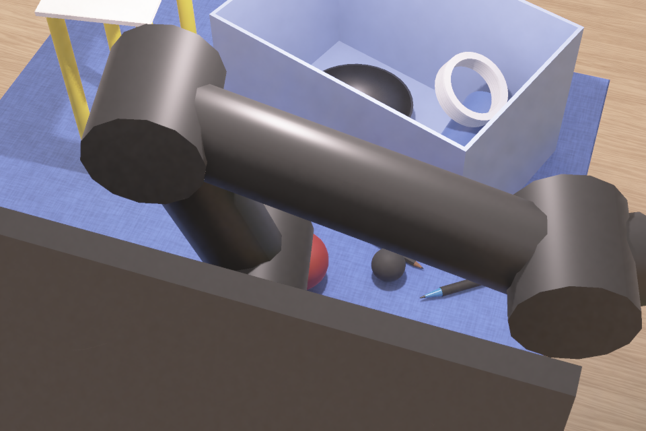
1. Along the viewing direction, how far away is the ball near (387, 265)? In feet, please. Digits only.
4.1
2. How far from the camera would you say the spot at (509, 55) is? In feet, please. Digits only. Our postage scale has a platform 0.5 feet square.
4.5
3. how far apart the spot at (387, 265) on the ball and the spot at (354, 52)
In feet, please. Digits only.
1.4
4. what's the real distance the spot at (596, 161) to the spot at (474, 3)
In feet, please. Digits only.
4
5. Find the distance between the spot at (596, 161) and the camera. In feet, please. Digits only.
8.1
